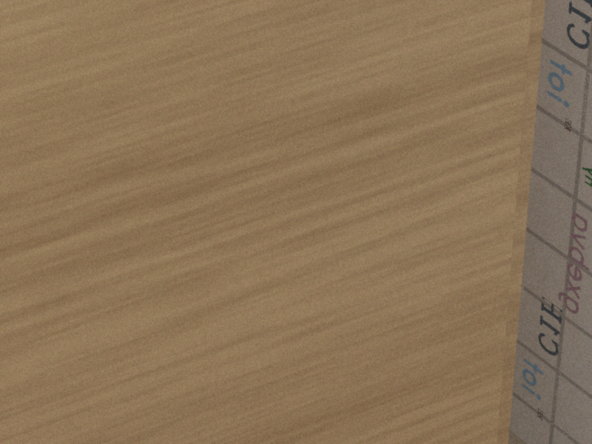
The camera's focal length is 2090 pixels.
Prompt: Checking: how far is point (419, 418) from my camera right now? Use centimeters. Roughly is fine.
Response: 93 centimetres

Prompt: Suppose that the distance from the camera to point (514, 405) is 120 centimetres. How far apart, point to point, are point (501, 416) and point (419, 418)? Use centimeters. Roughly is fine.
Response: 6 centimetres

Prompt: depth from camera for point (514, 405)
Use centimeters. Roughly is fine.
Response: 120 centimetres

